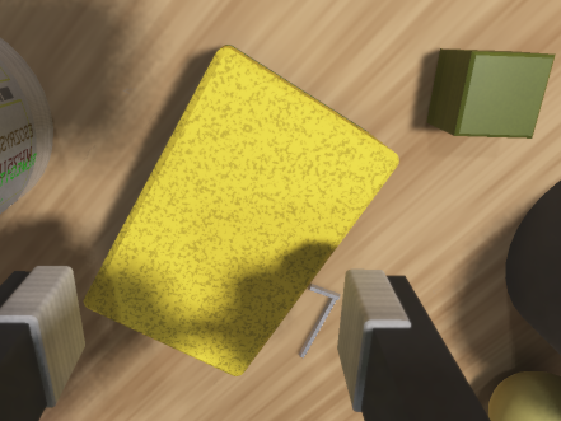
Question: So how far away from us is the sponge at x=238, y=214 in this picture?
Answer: The distance from the camera to the sponge at x=238, y=214 is 5.4 inches.

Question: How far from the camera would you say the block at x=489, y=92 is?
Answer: The camera sees the block at x=489, y=92 at a depth of 5.6 inches.

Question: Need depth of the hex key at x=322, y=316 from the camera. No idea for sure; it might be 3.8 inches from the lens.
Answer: Along the camera's viewing axis, the hex key at x=322, y=316 is 7.5 inches out.

